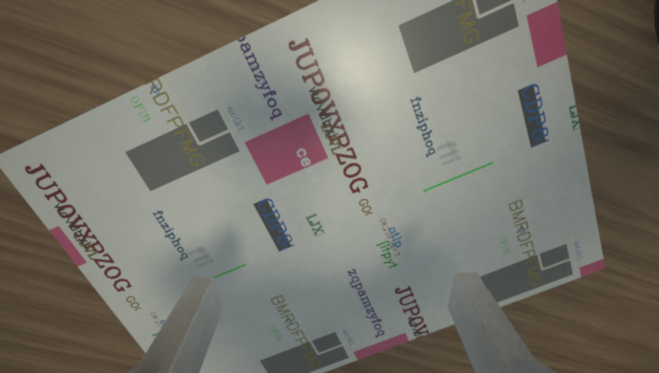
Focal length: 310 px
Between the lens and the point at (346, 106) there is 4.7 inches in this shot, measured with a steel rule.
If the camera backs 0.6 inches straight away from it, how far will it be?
5.3 inches.
